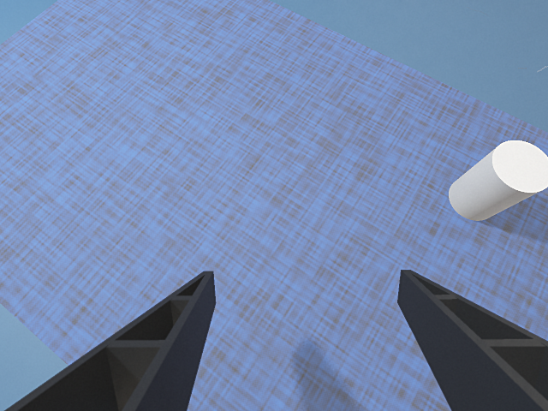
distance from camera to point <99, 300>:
17.9 centimeters.
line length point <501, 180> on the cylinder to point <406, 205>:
5.3 centimeters.
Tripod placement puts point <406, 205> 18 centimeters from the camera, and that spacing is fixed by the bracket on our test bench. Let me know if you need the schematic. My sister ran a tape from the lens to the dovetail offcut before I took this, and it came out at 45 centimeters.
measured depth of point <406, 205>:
18 centimeters.
